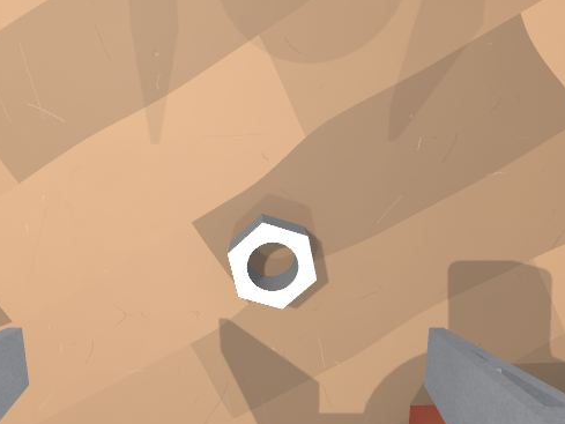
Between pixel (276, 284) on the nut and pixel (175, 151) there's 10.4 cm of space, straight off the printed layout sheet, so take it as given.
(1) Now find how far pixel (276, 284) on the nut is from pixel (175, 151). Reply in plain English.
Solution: It comes to 10.4 cm.
